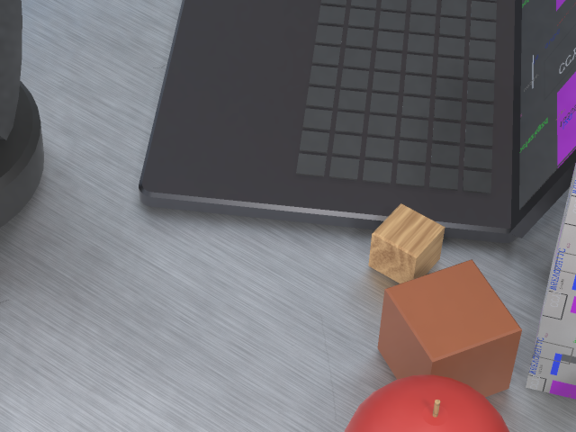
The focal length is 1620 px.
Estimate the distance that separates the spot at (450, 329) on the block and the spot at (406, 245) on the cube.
8 cm.
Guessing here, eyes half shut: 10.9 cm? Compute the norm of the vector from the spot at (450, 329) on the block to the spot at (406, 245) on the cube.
8 cm.
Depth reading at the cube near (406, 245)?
86.5 cm.
